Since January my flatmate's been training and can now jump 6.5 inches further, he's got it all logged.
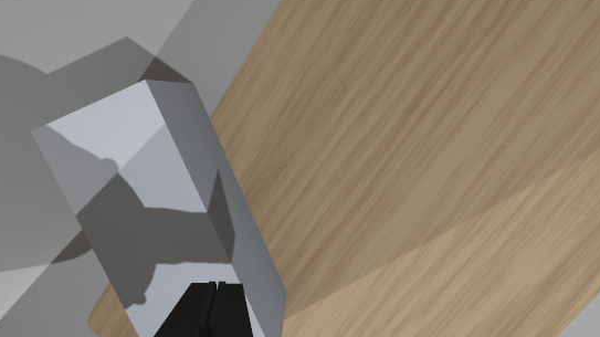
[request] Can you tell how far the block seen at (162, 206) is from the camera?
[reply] About 6.2 inches.
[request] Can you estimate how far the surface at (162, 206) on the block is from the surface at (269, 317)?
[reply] ~2.8 inches
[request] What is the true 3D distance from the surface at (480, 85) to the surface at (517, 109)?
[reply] That's roughly 0.9 inches.
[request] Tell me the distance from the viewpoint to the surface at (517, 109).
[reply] Around 8.2 inches.
